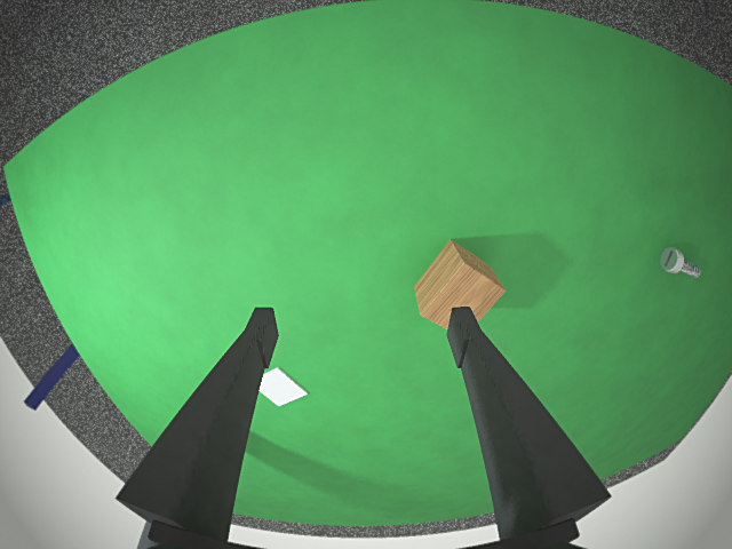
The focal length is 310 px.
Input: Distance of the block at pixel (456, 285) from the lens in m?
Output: 0.229
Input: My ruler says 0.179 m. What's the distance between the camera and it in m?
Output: 0.179
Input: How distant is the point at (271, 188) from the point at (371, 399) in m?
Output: 0.21
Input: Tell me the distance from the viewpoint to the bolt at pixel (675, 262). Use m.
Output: 0.182
